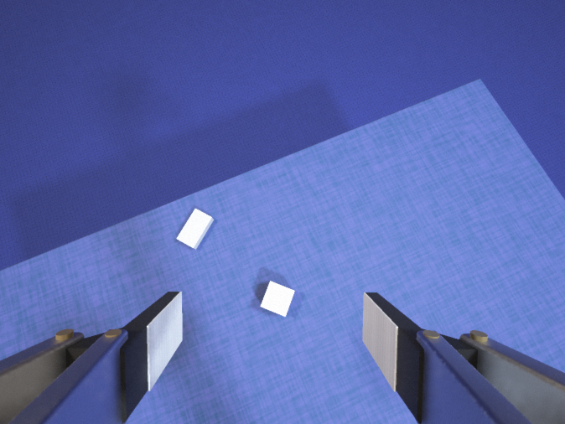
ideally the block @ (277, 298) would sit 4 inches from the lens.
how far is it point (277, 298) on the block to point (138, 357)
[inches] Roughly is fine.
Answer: 13 inches
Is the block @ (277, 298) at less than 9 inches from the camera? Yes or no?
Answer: no
